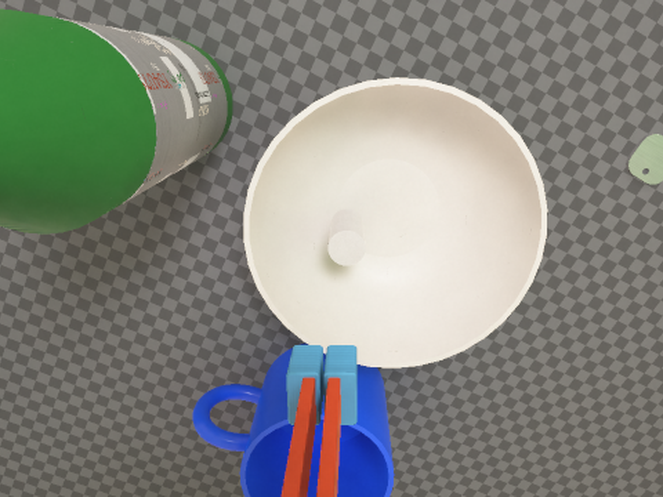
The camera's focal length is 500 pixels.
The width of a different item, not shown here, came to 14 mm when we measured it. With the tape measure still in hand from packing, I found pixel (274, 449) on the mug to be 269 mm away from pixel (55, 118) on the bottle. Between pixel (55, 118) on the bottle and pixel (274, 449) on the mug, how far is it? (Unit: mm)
269 mm.
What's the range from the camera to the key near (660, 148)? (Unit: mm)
291 mm.
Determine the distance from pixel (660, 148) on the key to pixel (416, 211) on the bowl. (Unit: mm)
150 mm.
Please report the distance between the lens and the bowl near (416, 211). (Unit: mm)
309 mm.
